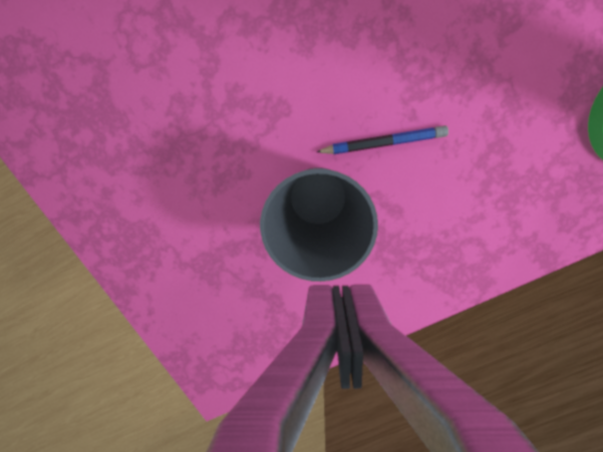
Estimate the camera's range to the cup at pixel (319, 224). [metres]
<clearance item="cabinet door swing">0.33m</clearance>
0.324m
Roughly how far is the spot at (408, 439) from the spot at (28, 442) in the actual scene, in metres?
1.43m
